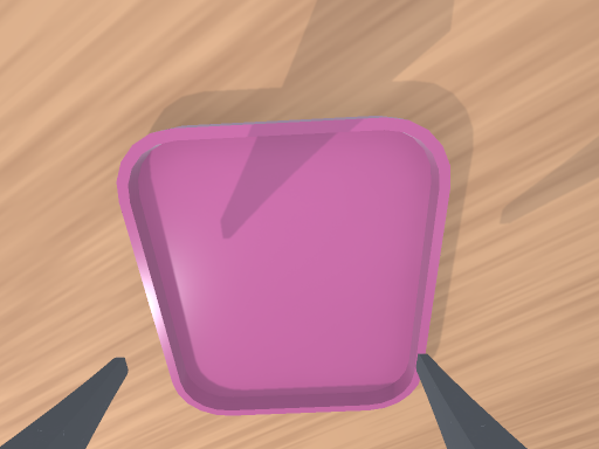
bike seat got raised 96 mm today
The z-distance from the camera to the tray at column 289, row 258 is 123 mm.
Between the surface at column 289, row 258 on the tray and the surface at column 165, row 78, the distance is 77 mm.
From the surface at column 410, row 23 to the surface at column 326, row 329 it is 120 mm.
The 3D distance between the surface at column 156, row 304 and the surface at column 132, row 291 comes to 18 mm.
